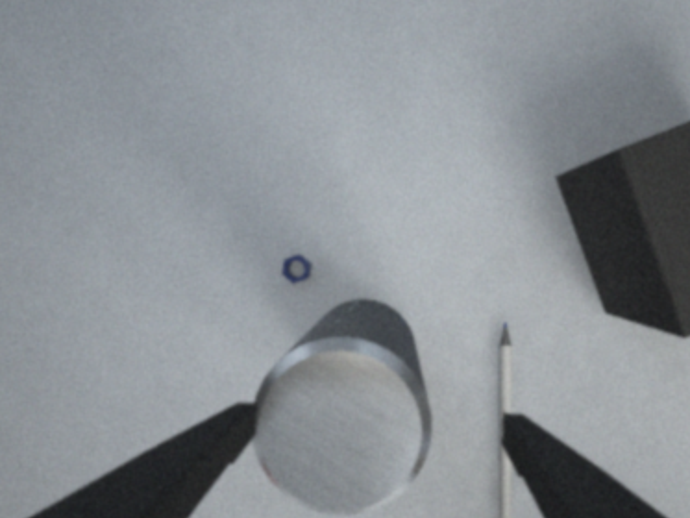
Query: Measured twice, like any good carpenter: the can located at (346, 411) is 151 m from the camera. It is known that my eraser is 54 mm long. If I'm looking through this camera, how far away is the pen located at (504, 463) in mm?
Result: Around 257 mm.
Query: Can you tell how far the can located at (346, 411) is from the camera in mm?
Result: About 151 mm, going by the photo. Is 151 m a typo?
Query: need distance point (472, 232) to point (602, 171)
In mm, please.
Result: I'd say 82 mm.
